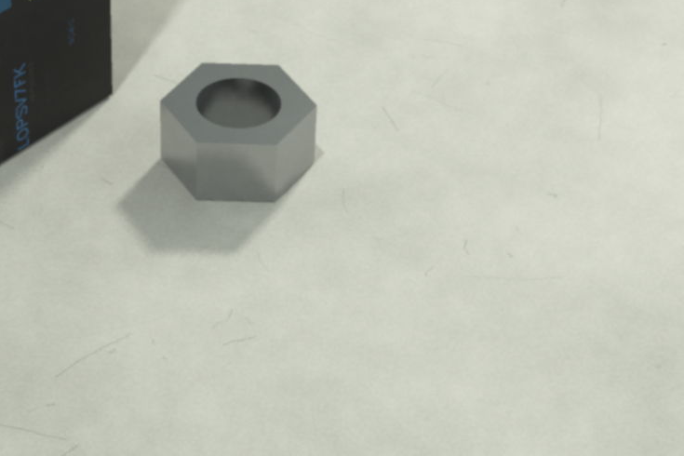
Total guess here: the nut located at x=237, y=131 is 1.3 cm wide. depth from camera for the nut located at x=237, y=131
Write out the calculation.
Real span ~ 3.7 cm
Edge pixels: (160, 129), (314, 134)
Apparent span = sqrt((314 - 160)**2 + (134 - 129)**2) = 154 px
Focal length ~ 2250 px
Distance from the camera = focal length * real span / apparent span = 2250 * 3.7 / 154 = 54.1 cm
